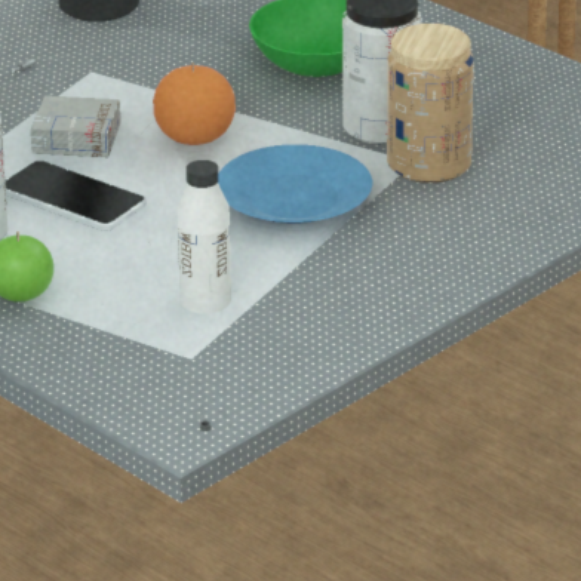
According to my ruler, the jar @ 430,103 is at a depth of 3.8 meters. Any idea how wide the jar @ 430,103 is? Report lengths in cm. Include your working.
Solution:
Distance ≈ 380.0 cm, as given
Endpoints: (387, 102), (471, 104)
Size in the image = √((471 - 387)² + (104 - 102)²) = 84 px
Focal length ≈ 3130 px
True size = distance · size in the image / focal length = 380.0 · 84 / 3130 = 10.2 cm
